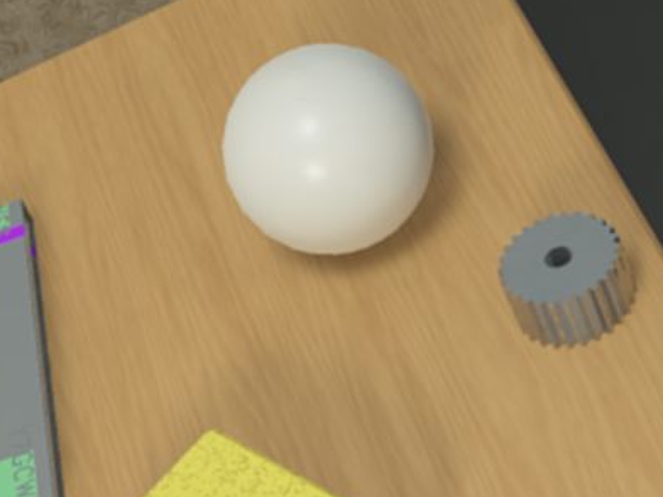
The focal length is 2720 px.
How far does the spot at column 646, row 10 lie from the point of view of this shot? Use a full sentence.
The distance between the lens and the spot at column 646, row 10 is 198.7 cm.
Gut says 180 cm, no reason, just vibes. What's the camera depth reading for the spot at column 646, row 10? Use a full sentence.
The depth of the spot at column 646, row 10 is 198.7 cm.
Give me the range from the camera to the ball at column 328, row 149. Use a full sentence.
The camera is separated from the ball at column 328, row 149 by 83 cm.
